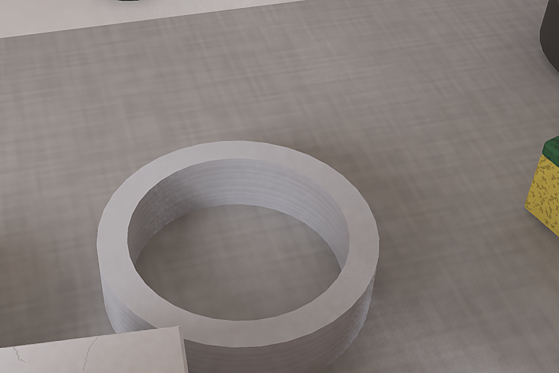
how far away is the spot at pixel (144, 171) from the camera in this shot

Around 13 inches.

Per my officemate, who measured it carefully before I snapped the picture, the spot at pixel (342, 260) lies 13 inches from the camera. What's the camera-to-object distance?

13 inches.

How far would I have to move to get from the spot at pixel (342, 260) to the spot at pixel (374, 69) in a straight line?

Around 5 inches.

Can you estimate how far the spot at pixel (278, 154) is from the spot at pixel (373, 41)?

Around 4.9 inches.

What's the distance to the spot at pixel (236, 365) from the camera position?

Around 11.2 inches.

